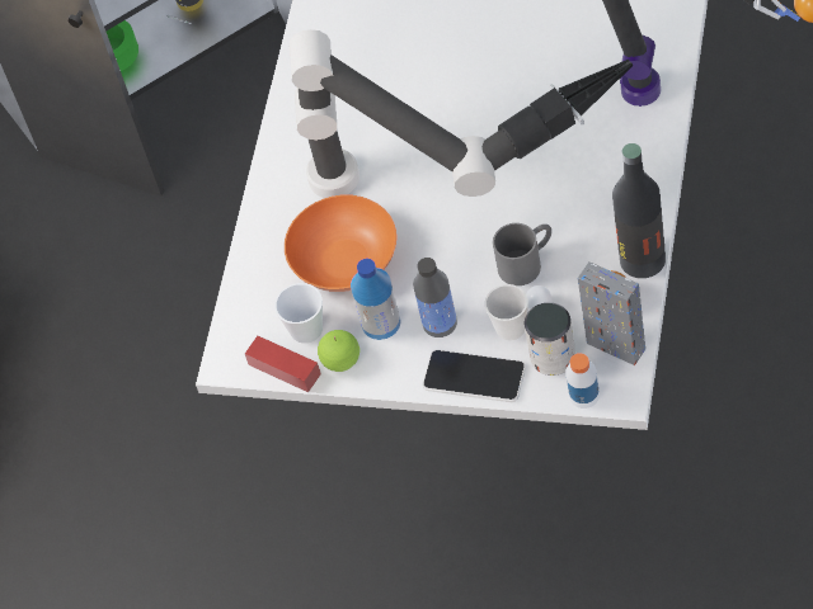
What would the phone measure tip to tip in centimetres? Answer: about 16 cm
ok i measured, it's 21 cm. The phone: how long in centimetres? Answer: 21 cm
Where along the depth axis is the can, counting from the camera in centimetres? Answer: about 526 cm
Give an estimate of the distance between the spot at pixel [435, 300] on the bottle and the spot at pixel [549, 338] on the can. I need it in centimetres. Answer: about 27 cm
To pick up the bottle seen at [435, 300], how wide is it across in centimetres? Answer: about 7 cm
